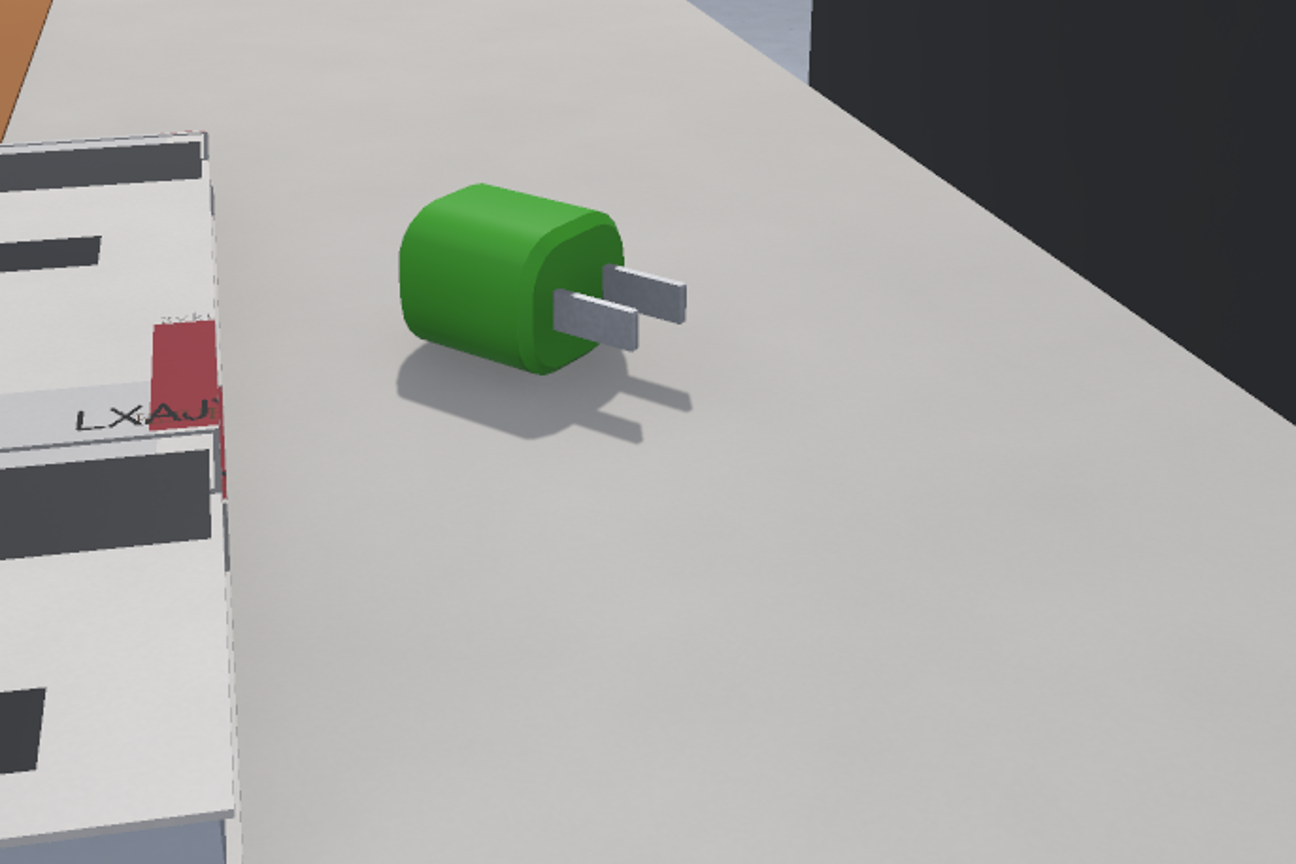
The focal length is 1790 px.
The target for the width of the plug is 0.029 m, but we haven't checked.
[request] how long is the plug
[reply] around 0.045 m
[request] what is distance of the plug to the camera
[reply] Around 0.264 m.
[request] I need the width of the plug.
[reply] Around 0.026 m across.
